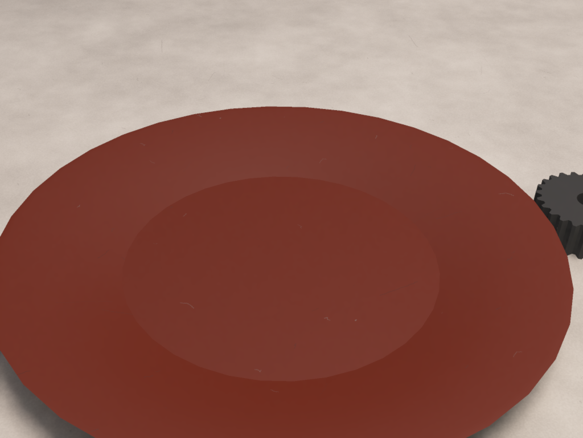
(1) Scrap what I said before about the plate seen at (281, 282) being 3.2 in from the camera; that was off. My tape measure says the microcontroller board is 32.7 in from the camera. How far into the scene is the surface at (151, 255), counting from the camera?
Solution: I'd say 12.8 in.
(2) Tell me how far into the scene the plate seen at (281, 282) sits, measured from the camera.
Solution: Looks like 12.3 in.
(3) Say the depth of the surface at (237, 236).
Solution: Depth: 13.3 in.
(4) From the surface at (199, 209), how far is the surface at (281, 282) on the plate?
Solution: About 2.6 in apart.
